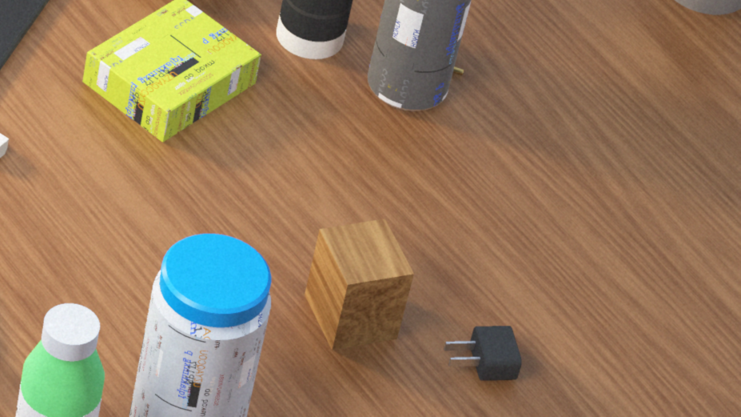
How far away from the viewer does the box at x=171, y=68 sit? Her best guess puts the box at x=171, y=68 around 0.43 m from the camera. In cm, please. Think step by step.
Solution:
Physical size ≈ 9.2 cm
Edge pixels: (113, 104), (229, 31)
Size in the image = √((229 - 113)² + (104 - 31)²) = 137 px
Focal length ≈ 3290 px
Depth = focal length × physical size / size in the image = 3290 × 9.2 / 137 = 220.9 cm
